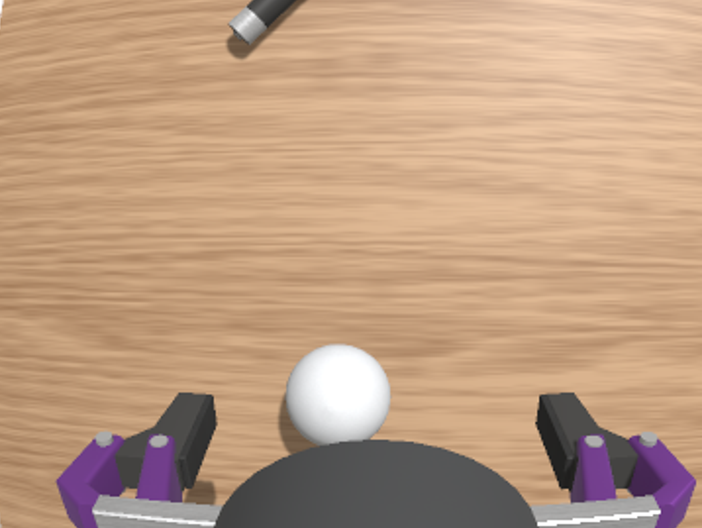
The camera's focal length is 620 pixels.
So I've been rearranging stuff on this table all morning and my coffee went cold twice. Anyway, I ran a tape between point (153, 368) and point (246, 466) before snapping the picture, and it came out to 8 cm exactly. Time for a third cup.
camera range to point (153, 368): 35 cm
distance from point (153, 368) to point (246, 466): 8 cm
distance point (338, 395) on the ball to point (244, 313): 9 cm
